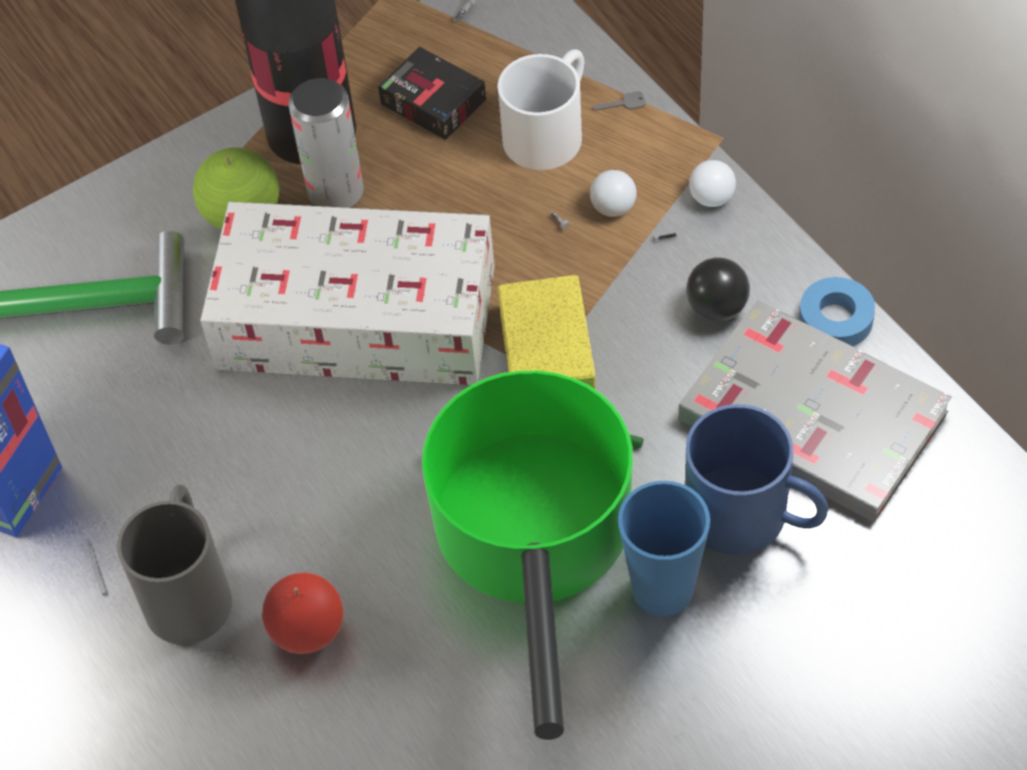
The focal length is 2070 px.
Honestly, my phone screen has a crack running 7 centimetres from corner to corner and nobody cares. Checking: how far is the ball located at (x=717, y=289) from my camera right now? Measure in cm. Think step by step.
Physical size: about 5.5 cm
Edges: (686, 289), (749, 289)
Size in the image = 749 - 686 = 63 px
Depth = focal length * physical size / size in the image = 2070 * 5.5 / 63 = 180.7 cm
